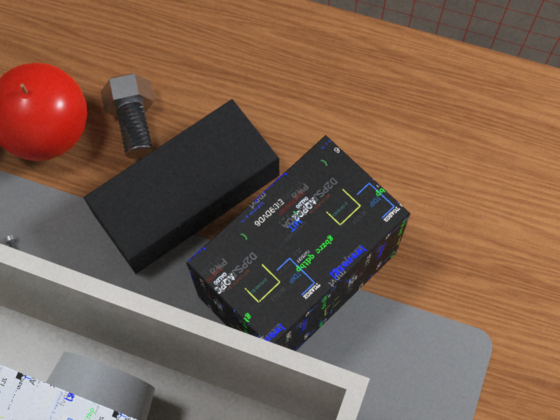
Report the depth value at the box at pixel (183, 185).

26.1 inches.

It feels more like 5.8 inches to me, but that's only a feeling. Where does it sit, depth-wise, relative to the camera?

26.1 inches.

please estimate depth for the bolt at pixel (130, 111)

27.4 inches.

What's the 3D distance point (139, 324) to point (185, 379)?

5.3 inches.

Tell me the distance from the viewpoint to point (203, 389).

25.7 inches.

